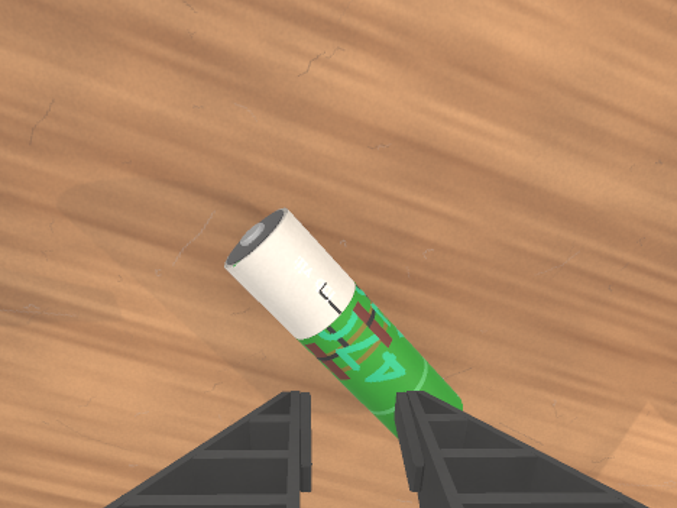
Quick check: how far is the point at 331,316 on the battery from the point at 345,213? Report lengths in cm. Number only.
2.5

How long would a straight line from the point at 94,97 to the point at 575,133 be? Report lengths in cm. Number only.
10.4

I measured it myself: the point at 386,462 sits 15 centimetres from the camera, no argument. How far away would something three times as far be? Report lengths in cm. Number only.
45

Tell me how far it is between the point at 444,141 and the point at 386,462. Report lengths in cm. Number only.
8.8

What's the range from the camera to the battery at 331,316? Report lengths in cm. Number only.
11.3

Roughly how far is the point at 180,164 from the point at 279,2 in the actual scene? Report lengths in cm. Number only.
3.9

